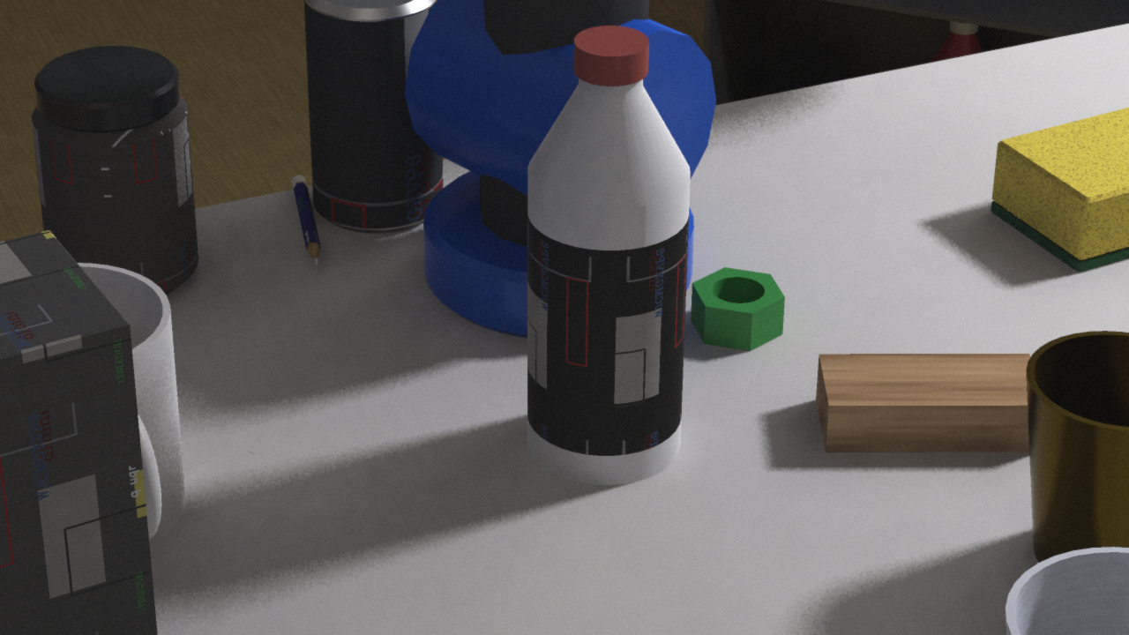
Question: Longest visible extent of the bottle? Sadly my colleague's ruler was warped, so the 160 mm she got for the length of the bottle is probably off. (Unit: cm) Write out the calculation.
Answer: Depth ≈ 107.1 cm
Edge pixels: (609, 26), (609, 484)
Apparent size = 484 - 26 = 458 px
Focal length ≈ 2590 px
Physical size = depth · apparent size / focal length = 107.1 · 458 / 2590 = 18.9 cm
